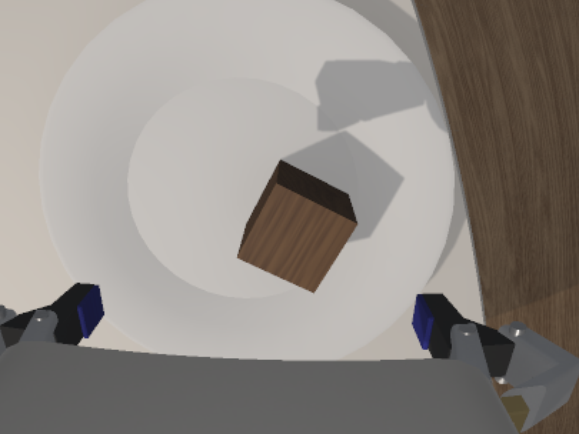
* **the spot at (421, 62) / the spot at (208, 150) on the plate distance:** 11 centimetres
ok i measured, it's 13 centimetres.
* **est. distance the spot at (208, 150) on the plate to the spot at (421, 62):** 13 centimetres
